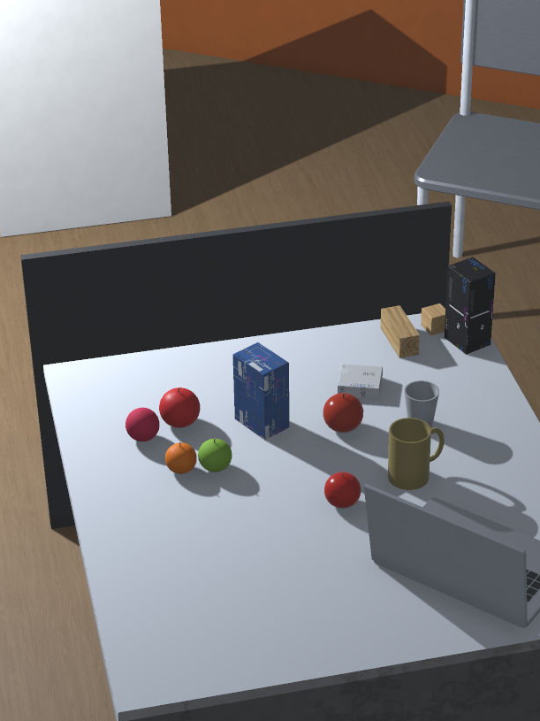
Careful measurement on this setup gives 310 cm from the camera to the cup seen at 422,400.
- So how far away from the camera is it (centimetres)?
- 310 cm
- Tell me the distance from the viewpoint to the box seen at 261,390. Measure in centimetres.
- 308 cm
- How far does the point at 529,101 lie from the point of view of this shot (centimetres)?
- 533 cm
